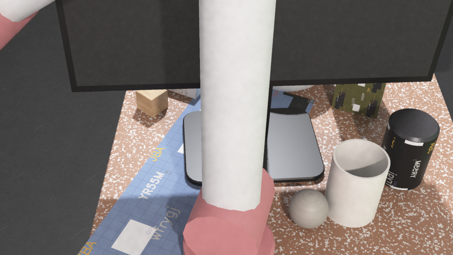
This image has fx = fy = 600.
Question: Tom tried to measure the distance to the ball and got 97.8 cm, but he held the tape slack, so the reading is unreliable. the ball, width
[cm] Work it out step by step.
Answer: Distance from the camera ≈ 83.6 cm
Edges: (288, 208), (328, 208)
Apparent size = 328 - 288 = 40 px
Actual size = distance from the camera * apparent size / focal length = 83.6 * 40 / 600 = 5.6 cm
